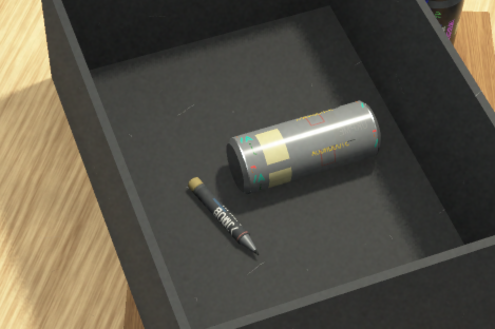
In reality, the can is 5 cm wide.
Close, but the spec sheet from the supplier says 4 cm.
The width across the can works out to 4 cm.
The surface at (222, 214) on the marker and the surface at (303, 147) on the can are 7 cm apart.
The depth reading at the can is 90 cm.
